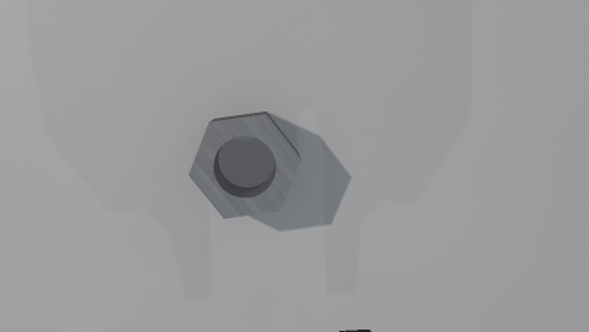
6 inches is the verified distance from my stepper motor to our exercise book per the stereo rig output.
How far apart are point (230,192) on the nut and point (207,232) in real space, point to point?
0.8 inches
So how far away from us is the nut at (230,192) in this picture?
5.3 inches
